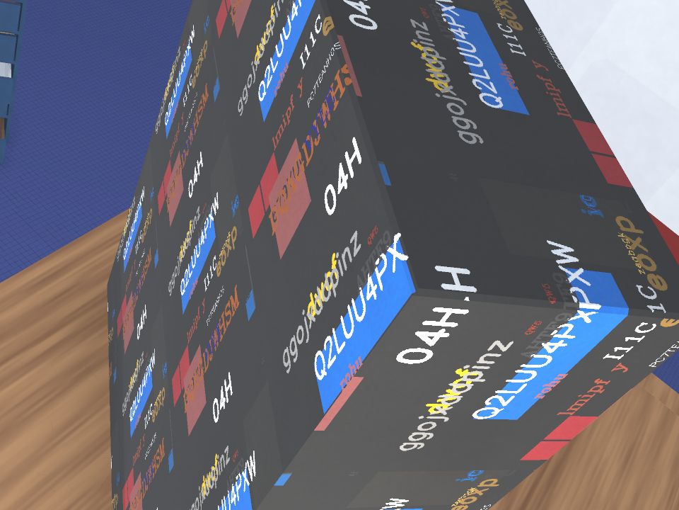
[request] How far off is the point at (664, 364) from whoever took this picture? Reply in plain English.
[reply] I'd estimate 3023 mm.
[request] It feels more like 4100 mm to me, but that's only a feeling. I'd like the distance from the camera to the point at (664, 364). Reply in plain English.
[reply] The depth is 3023 mm.
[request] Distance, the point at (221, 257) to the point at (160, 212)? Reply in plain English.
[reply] They're about 80 mm apart.
